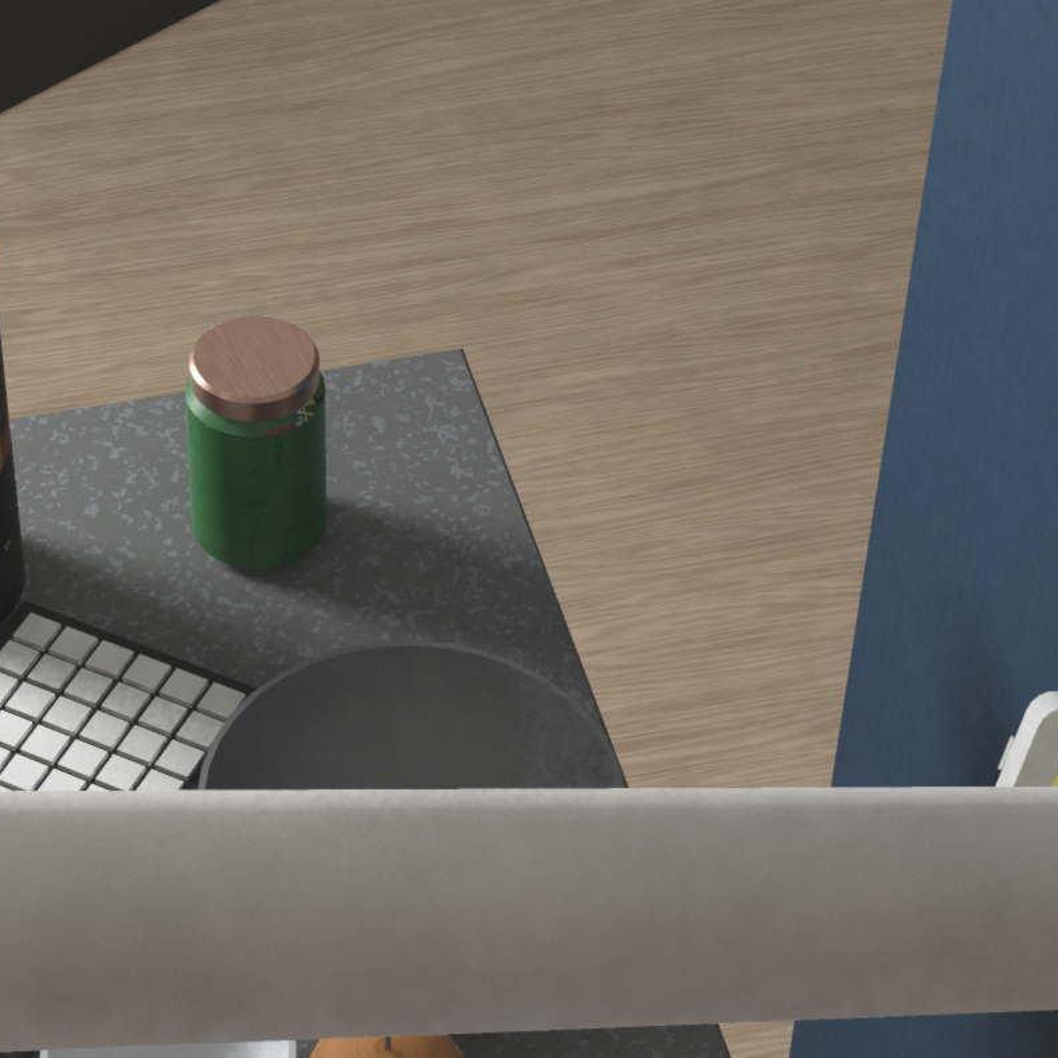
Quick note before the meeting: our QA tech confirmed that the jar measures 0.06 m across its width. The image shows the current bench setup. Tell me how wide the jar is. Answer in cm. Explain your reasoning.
True span ≈ 6.0 cm (your figure)
No estimate is needed, so the answer is 6.0 cm.
